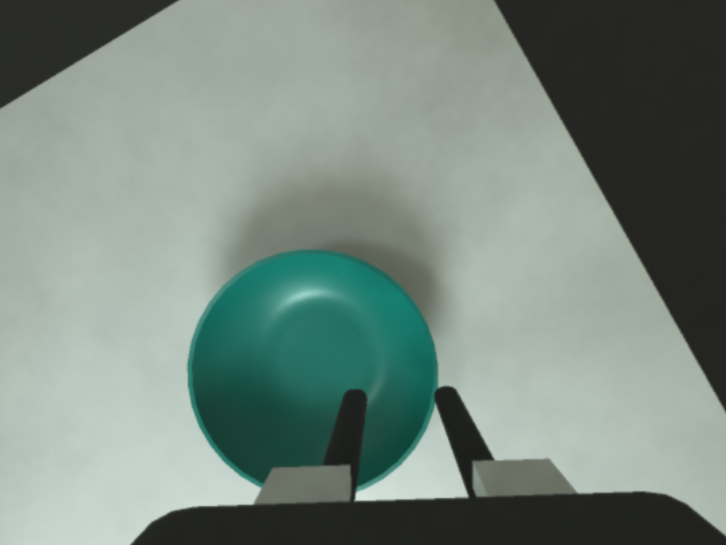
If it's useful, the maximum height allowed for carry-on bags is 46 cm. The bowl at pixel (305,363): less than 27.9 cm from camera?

Yes

